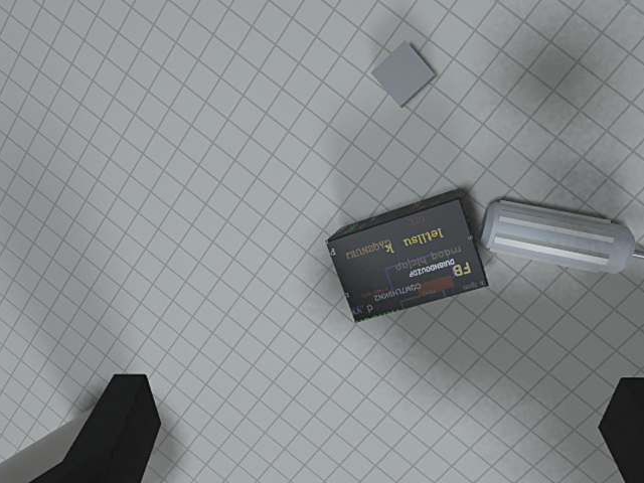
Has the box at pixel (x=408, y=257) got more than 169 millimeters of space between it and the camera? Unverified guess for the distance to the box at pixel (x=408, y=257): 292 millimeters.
Yep.
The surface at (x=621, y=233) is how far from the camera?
About 211 millimeters from the camera.
